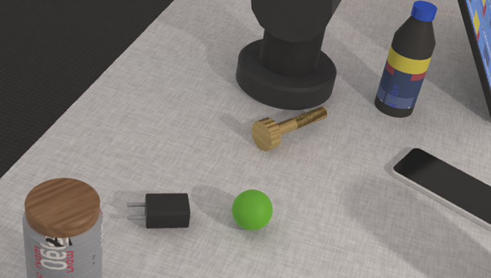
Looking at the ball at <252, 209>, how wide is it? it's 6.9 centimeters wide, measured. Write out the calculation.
Real size ≈ 6.9 cm (your figure)
There's nothing to calculate: the width is 6.9 cm.
